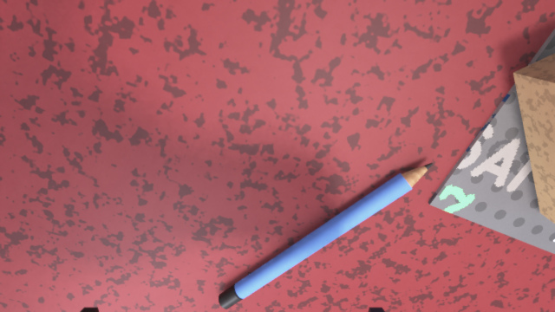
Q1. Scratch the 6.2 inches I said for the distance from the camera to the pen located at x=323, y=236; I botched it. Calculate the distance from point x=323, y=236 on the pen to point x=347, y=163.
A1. About 1.3 inches.

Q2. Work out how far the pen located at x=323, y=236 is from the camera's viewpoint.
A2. About 5.5 inches from the camera.

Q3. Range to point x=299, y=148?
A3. I'd estimate 5.1 inches.

